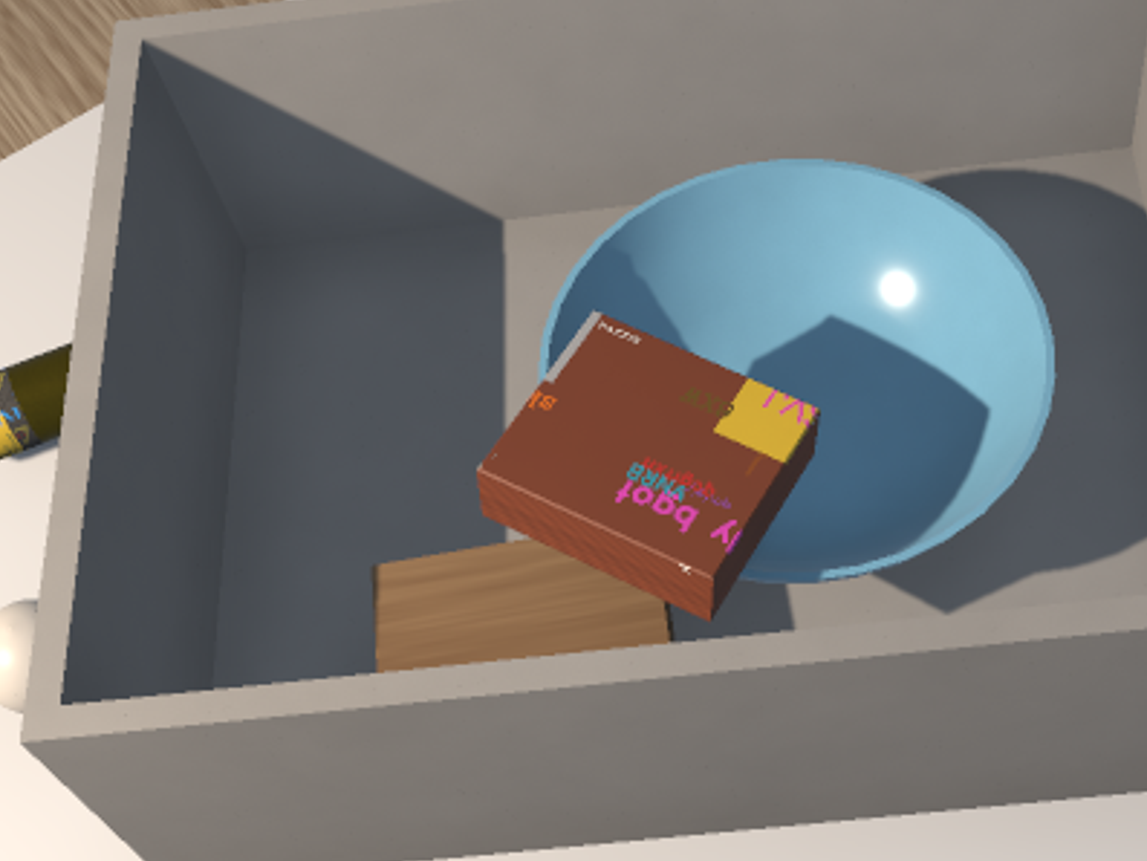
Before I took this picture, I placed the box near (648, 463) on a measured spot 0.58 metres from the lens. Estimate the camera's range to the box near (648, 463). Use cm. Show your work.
Distance from the camera ≈ 58.0 cm (your figure)
Answer: 58.0 cm
